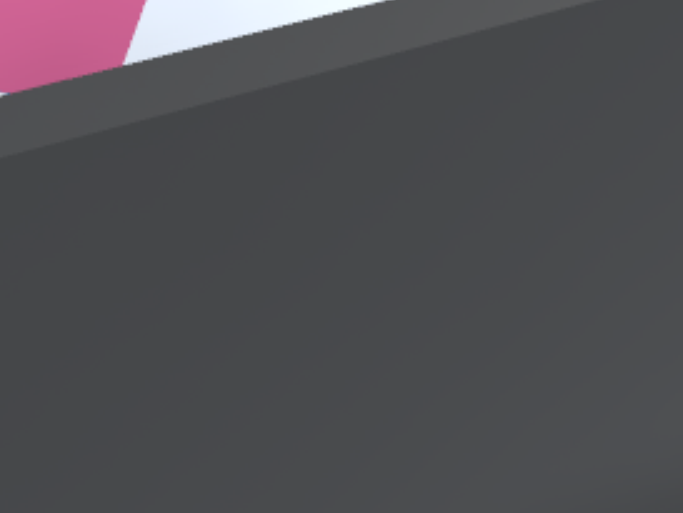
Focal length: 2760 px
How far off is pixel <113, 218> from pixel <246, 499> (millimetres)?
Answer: 95 mm.
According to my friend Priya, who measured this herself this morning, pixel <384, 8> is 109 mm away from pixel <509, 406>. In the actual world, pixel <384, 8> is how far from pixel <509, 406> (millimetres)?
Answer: 109 mm.
